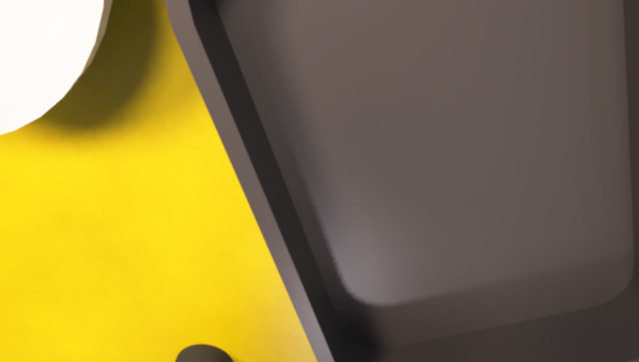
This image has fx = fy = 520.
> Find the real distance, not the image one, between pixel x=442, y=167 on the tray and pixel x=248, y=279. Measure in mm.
About 93 mm
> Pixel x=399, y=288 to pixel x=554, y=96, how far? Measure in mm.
About 95 mm
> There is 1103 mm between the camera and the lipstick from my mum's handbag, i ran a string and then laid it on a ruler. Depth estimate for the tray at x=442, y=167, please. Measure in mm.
About 188 mm
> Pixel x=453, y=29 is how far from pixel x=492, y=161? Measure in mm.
About 50 mm
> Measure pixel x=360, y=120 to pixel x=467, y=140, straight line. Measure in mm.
About 38 mm
